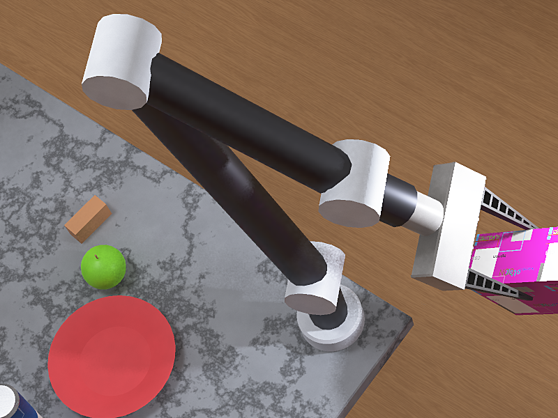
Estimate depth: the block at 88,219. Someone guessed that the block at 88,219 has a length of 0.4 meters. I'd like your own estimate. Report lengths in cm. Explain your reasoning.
Actual span ≈ 6.6 cm
Edges: (72, 235), (104, 203)
Span in the image = √((104 − 72)² + (235 − 203)²) = 45 px
Focal length ≈ 1590 px
Depth = focal length × actual span / span in the image = 1590 × 6.6 / 45 = 233.2 cm
